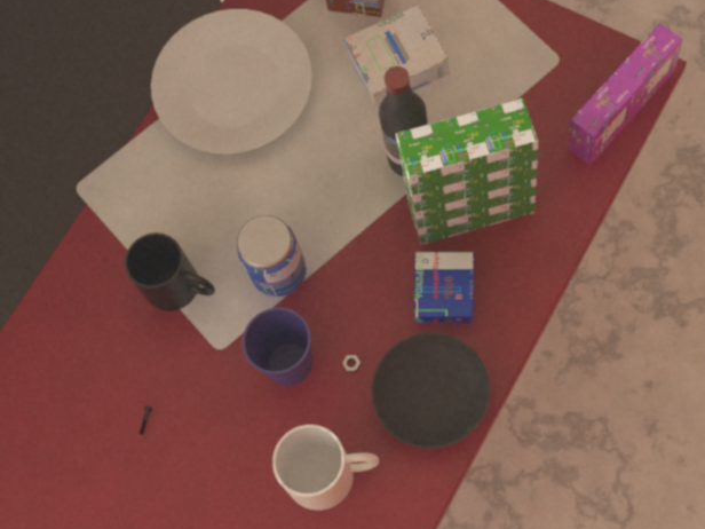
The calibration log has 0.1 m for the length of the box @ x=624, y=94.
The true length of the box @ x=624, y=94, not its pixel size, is 0.1 m.
